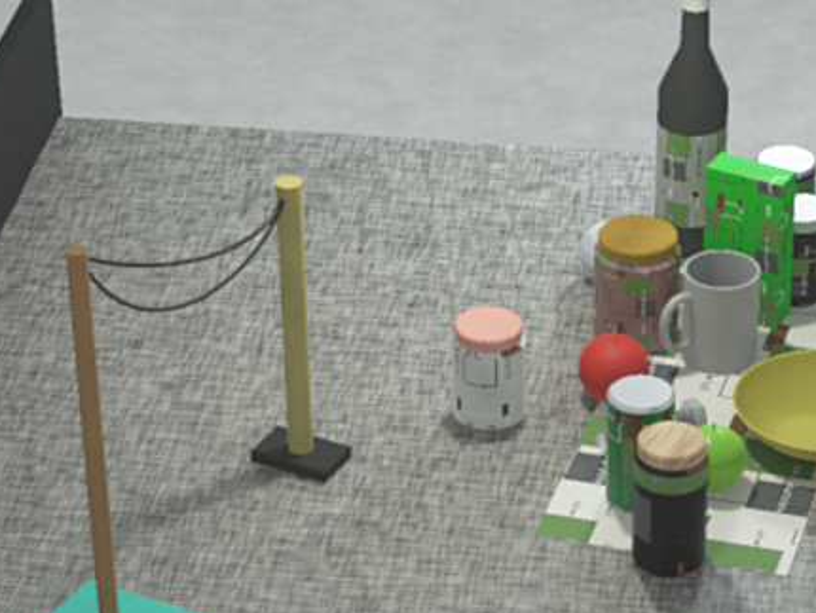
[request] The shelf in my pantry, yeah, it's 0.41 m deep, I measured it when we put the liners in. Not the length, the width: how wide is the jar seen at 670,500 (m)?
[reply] 0.07 m
